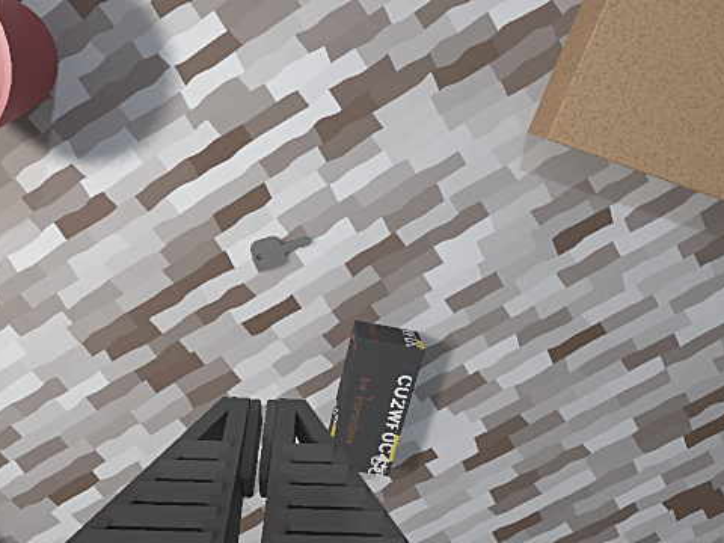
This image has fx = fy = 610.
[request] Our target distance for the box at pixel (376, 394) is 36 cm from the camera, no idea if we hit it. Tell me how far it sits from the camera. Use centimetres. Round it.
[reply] 40
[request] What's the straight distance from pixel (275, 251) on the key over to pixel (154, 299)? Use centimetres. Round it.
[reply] 9
